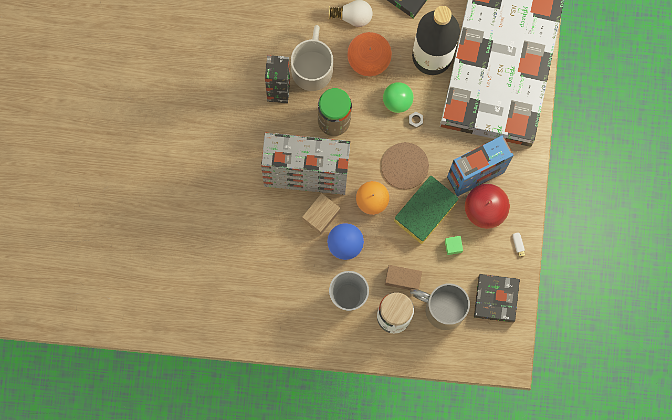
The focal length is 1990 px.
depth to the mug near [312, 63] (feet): 12.2
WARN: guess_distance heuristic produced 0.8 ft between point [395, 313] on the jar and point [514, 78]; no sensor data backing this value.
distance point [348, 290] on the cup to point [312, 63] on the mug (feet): 1.4
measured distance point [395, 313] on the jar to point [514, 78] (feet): 1.6
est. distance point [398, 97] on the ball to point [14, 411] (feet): 4.4
